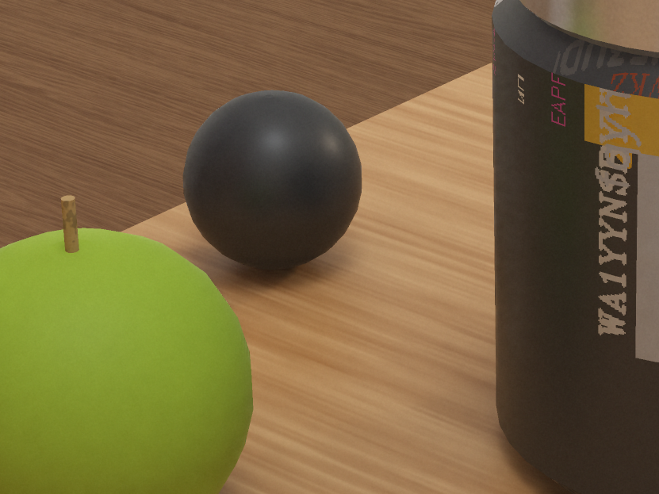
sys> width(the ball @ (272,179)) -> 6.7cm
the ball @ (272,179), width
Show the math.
Real size = 6.7 cm, as given
There's nothing to calculate: the width is 6.7 cm.
